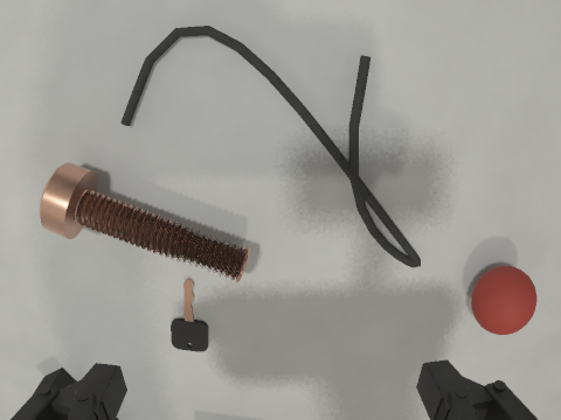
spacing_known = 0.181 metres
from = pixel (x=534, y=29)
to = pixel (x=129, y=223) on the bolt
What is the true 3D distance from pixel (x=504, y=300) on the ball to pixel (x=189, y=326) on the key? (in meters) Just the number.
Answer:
0.137
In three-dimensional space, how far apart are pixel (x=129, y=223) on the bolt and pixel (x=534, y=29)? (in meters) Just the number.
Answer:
0.181
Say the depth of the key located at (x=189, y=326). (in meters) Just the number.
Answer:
0.165
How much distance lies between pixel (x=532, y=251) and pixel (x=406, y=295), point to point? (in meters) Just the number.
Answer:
0.069
